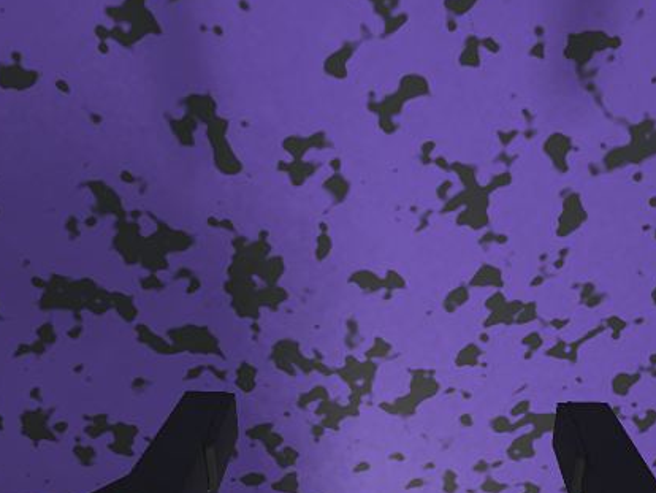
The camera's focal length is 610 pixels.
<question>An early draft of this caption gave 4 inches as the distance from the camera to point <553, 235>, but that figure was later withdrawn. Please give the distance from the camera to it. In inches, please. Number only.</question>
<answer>5.3</answer>
